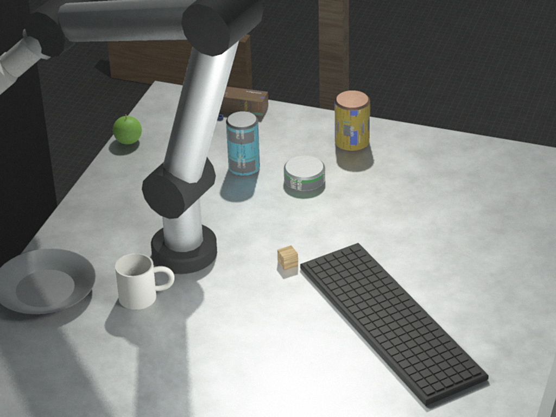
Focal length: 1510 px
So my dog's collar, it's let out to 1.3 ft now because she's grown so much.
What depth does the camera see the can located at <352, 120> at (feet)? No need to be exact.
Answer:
Around 10 ft.
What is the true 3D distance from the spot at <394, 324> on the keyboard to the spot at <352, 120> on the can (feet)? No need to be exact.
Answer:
Around 2 ft.
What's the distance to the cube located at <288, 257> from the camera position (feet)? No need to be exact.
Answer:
Around 9 ft.
